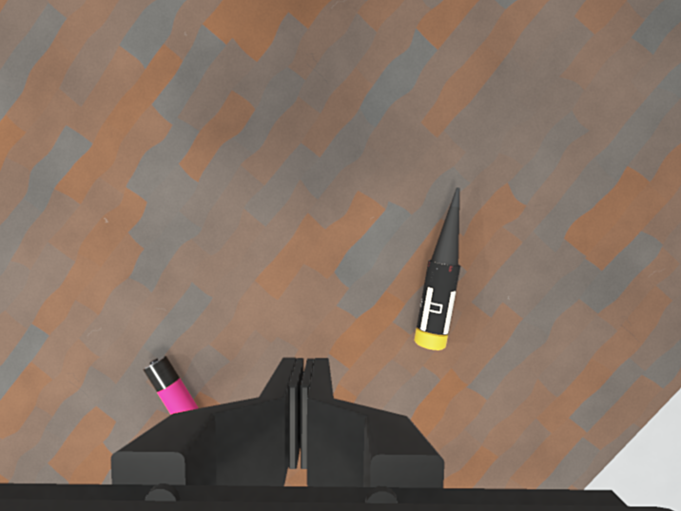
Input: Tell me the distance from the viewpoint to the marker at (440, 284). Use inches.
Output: 8.2 inches
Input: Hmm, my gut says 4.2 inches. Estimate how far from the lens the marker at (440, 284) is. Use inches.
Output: 8.2 inches
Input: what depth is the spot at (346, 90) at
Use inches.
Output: 8.4 inches
